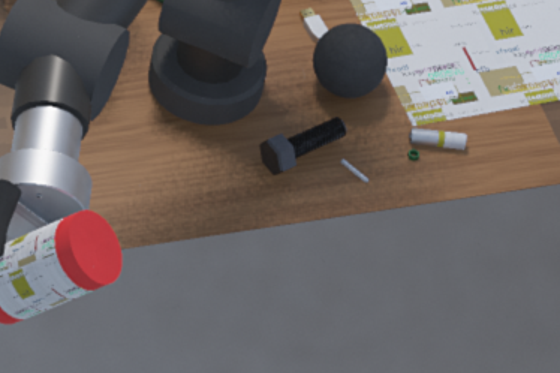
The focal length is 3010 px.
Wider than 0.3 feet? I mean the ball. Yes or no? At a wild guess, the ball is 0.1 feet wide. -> no
